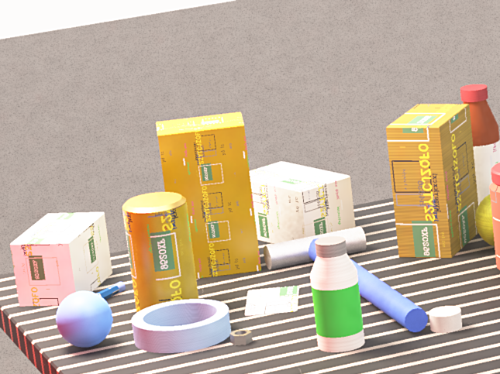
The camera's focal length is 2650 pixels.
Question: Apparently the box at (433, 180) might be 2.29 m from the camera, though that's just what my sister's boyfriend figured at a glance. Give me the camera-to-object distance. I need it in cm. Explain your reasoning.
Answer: Actual size ≈ 17.2 cm
Edges: (426, 103), (440, 257)
Apparent size = √((440 − 426)² + (257 − 103)²) = 155 px
Distance = focal length × actual size / apparent size = 2650 × 17.2 / 155 = 294.1 cm
